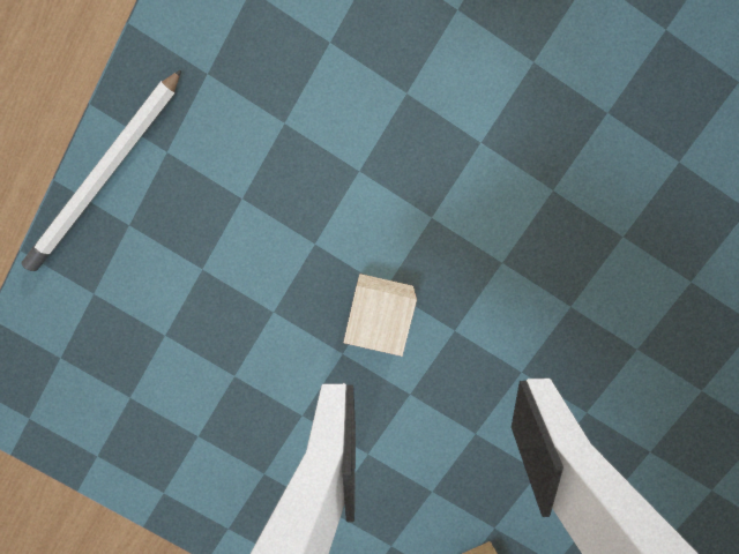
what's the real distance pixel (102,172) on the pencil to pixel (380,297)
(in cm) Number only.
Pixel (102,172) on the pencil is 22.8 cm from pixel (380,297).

22.8

